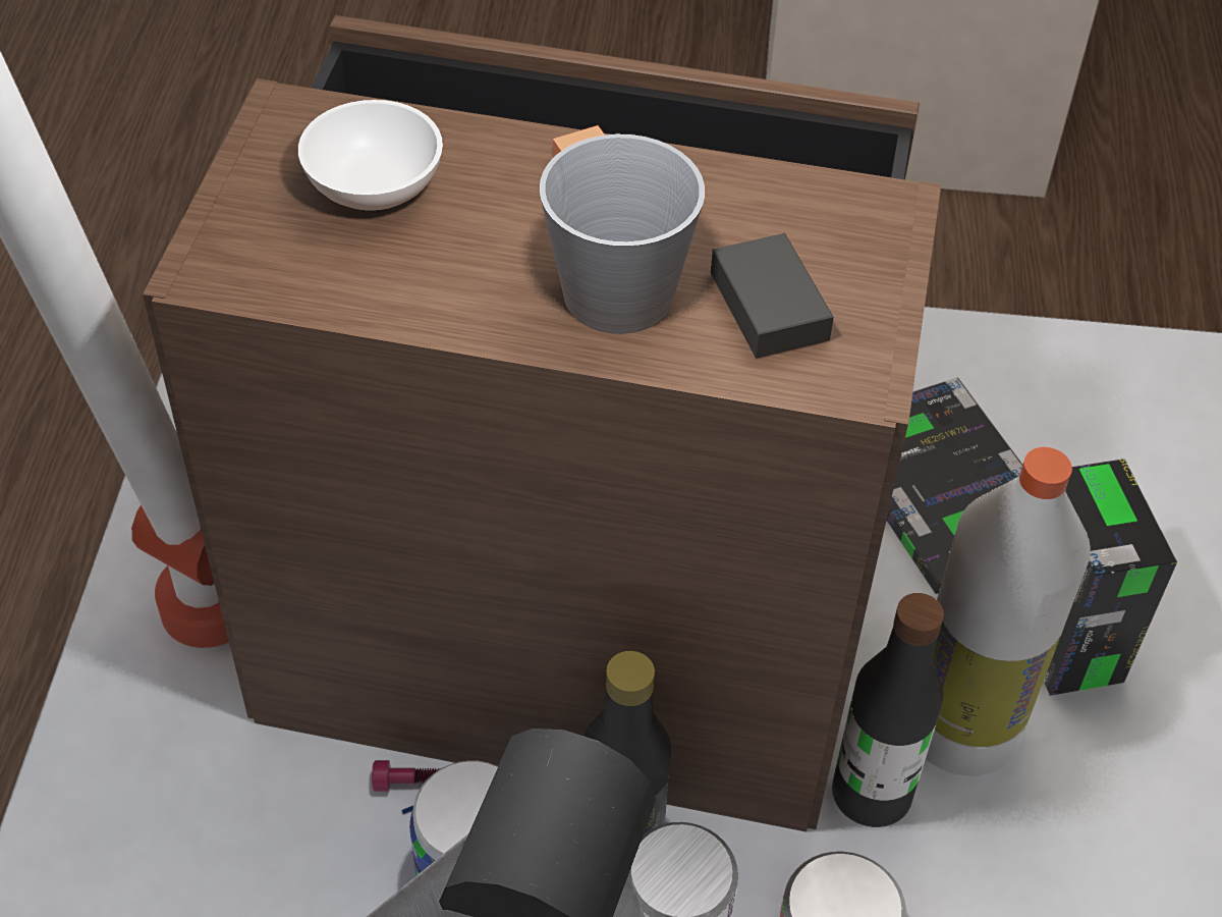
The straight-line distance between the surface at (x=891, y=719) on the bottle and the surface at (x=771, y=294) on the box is 352 millimeters.
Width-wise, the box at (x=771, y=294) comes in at 49 millimeters.
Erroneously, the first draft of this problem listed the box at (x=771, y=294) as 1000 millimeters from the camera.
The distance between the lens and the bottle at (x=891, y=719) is 1213 millimeters.
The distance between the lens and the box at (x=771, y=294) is 1004 millimeters.
